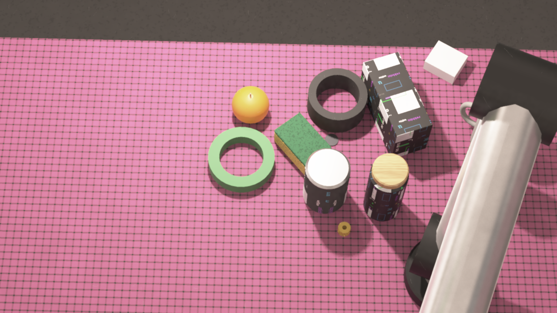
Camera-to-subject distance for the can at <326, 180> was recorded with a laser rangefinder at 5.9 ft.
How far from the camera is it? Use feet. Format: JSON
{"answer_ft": 5.9}

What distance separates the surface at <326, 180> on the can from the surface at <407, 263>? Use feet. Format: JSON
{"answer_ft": 0.6}

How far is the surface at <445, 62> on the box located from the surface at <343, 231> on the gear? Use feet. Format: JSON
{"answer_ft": 1.2}

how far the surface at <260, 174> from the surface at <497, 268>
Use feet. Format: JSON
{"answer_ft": 2}

